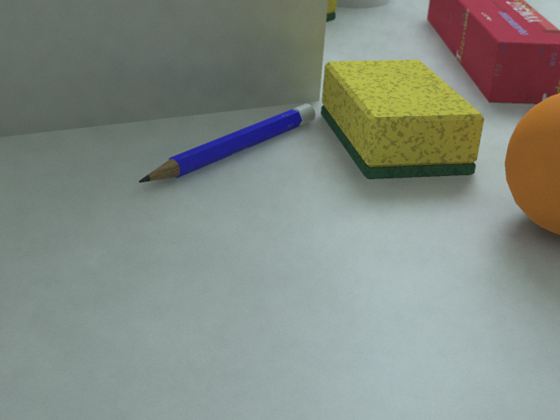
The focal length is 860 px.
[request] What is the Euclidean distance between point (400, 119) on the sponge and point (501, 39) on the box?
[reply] 0.144 m
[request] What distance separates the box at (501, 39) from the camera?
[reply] 0.52 m
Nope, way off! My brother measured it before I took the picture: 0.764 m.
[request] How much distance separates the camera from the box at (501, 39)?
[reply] 0.764 m
